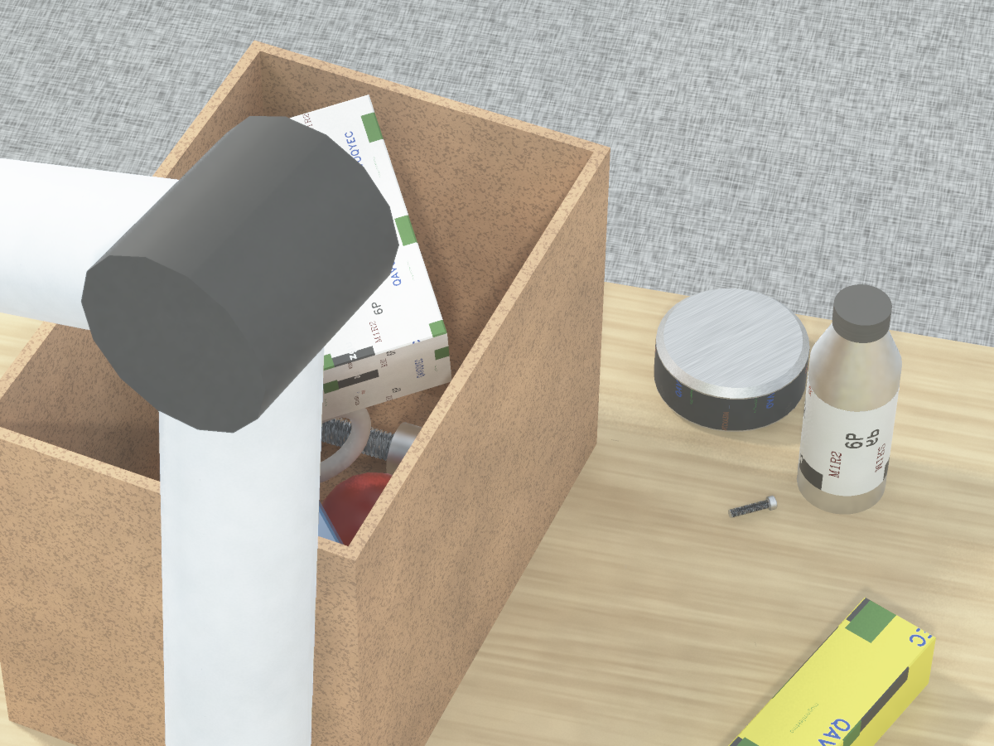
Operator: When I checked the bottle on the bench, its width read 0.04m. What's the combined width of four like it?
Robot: 0.16m
